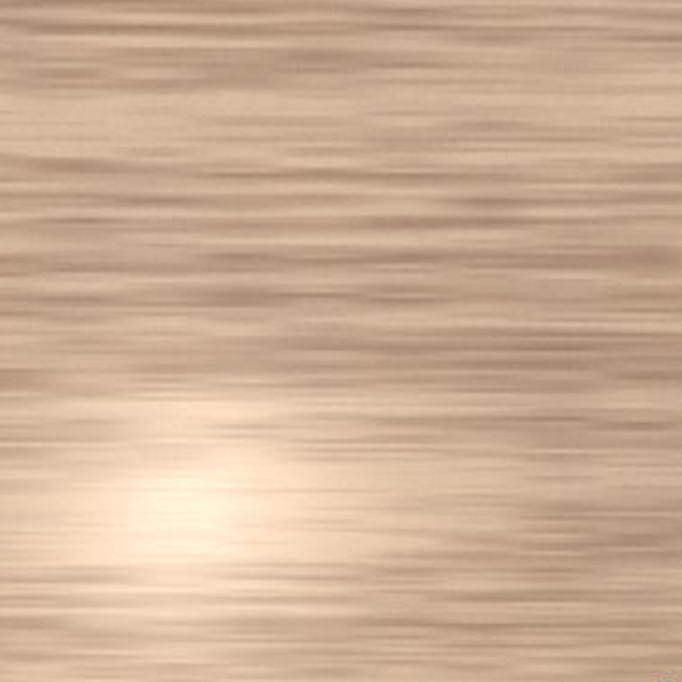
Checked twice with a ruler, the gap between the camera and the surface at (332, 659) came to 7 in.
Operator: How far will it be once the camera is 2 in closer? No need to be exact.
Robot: It works out to 5 in.
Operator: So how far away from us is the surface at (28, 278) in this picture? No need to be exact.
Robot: 7 in from the camera.
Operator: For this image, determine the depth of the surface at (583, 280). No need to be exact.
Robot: 6 in from the camera.
